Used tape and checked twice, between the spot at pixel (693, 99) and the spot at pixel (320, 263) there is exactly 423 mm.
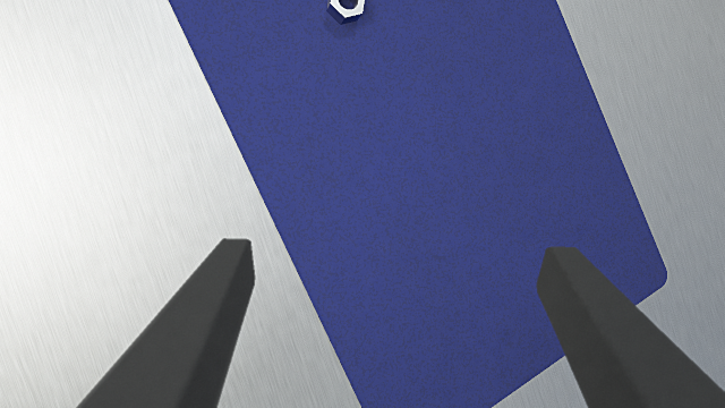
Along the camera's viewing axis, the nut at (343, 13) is 357 mm out.
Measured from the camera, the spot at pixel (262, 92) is 348 mm away.
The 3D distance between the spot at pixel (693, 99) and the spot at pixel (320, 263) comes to 423 mm.
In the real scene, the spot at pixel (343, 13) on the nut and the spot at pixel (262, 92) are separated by 87 mm, point to point.
